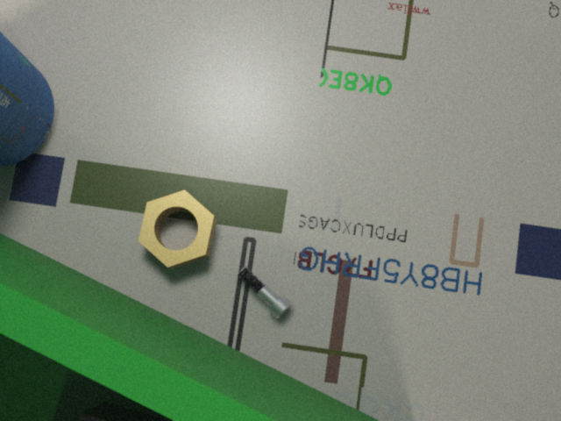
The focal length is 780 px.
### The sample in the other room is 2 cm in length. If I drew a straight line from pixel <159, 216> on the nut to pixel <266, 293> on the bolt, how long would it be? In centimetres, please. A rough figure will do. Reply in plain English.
approx 7 cm

